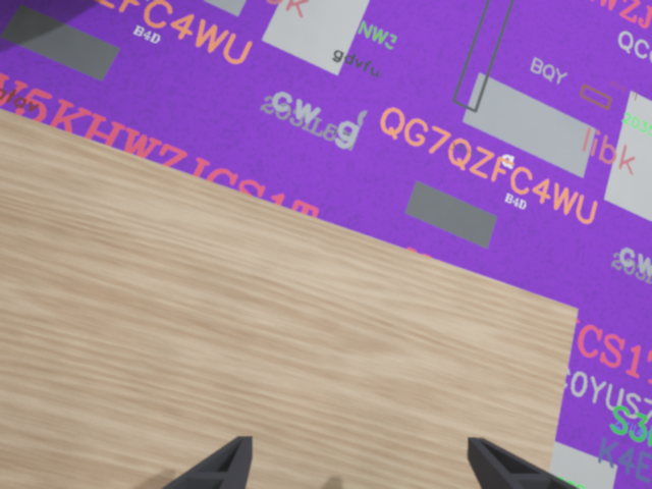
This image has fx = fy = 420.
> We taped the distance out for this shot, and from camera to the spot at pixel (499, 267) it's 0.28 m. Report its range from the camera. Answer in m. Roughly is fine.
0.28
